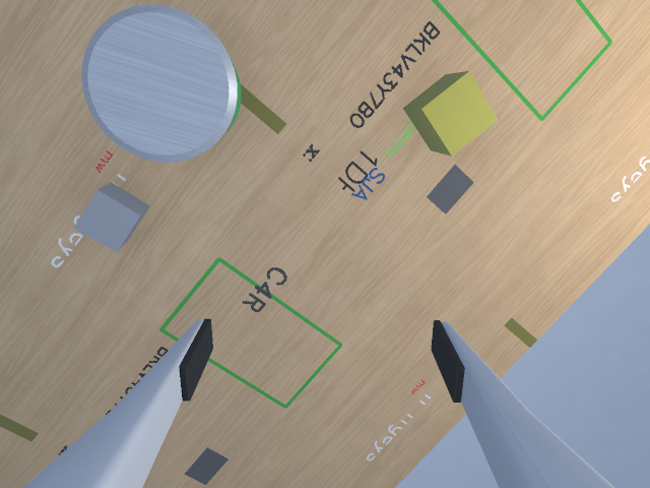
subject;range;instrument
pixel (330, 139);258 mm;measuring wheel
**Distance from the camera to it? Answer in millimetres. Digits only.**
258

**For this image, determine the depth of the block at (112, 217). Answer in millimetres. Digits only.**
229

